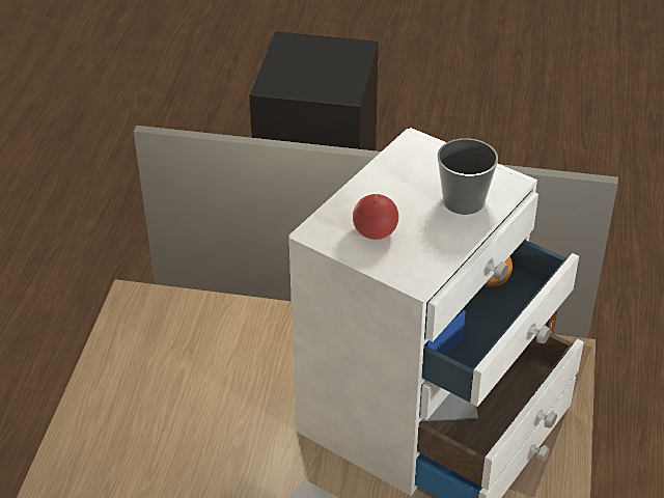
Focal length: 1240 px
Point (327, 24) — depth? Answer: 4.25 m
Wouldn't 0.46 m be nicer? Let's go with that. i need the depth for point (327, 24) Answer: 4.25 m
